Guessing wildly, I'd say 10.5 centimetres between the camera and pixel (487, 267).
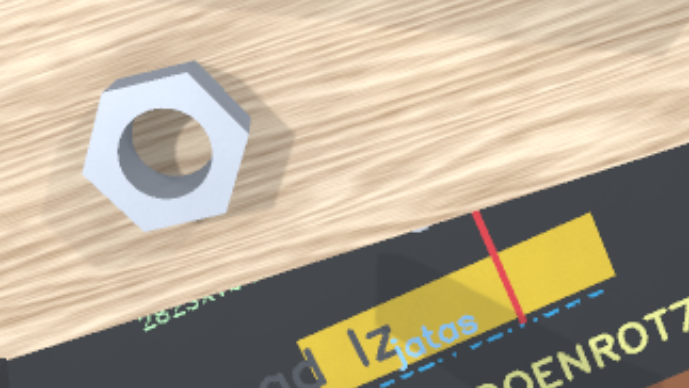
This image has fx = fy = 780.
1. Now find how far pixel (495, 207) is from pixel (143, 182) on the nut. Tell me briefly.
I get 10.2 centimetres.
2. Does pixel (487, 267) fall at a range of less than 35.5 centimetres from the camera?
Yes.
